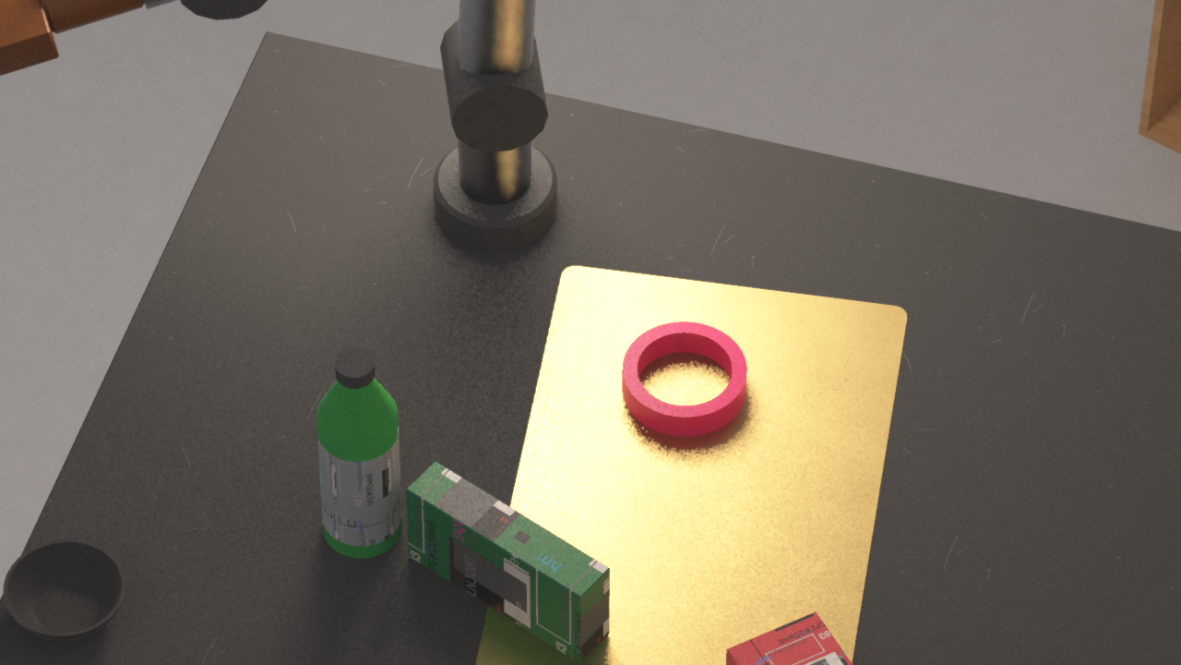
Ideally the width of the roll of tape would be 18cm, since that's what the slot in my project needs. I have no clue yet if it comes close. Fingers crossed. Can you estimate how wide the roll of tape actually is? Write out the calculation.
Depth ≈ 402.7 cm
Edges: (622, 379), (745, 379)
Apparent size = 745 − 622 = 123 px
Focal length ≈ 5070 px
True size = depth × apparent size ÷ focal length = 402.7 × 123 ÷ 5070 = 9.8 cm
